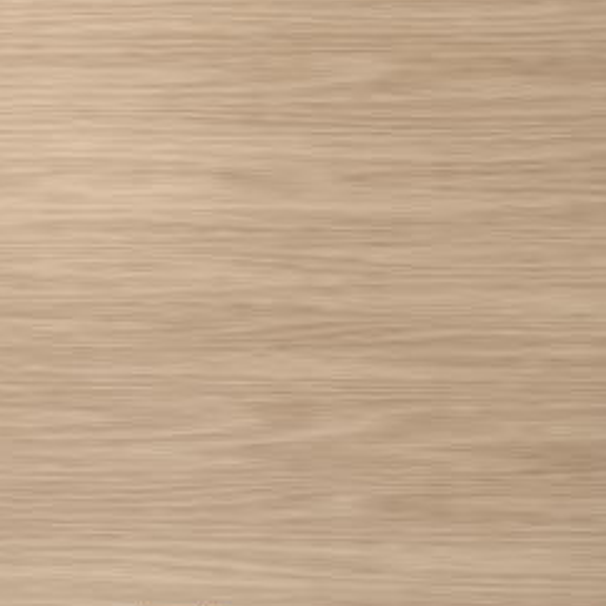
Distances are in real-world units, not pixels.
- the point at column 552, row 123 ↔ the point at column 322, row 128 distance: 68 mm
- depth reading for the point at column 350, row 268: 278 mm
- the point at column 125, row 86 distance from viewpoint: 309 mm
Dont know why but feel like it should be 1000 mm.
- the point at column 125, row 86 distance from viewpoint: 309 mm
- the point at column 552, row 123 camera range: 285 mm
